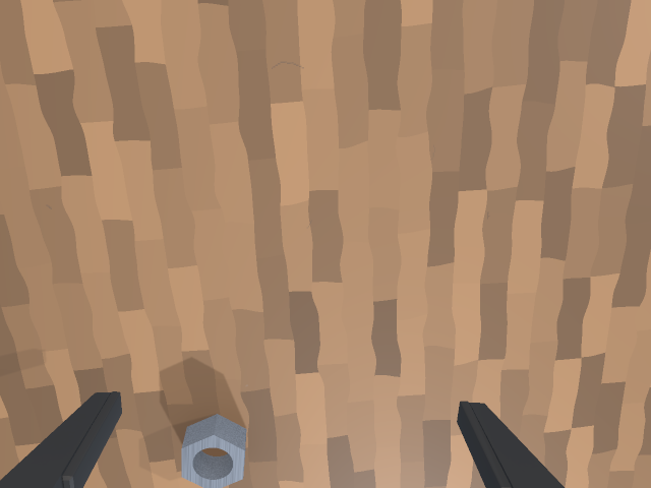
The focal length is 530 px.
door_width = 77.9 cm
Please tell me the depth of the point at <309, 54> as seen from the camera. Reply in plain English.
17.8 cm from the camera.

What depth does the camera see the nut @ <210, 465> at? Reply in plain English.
Its depth is about 22.7 cm.

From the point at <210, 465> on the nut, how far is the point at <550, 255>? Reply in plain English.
I'd say 16.7 cm.

